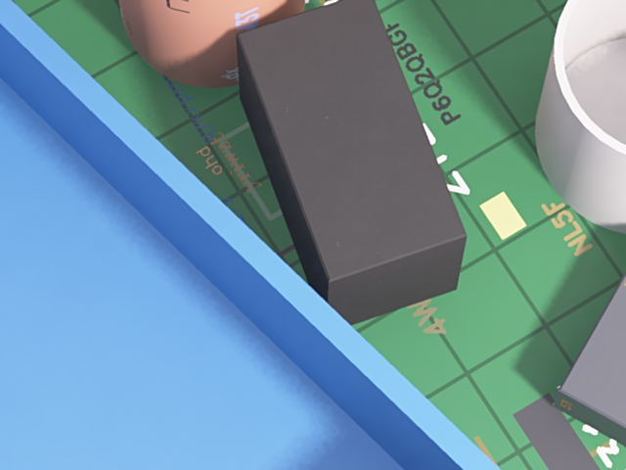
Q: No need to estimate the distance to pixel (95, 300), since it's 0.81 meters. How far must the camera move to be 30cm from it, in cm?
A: 51
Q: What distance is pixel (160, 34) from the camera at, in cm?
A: 79.8
